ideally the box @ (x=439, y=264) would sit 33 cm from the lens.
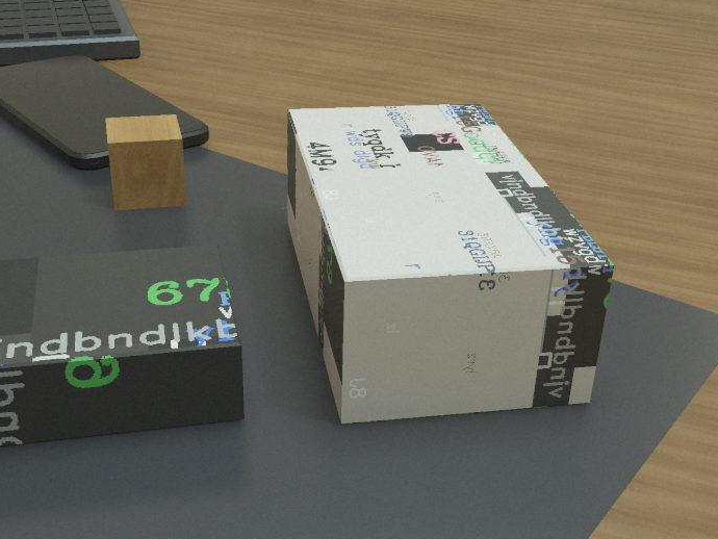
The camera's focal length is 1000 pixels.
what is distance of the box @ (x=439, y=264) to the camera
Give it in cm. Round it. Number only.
29
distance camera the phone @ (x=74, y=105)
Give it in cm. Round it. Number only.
52
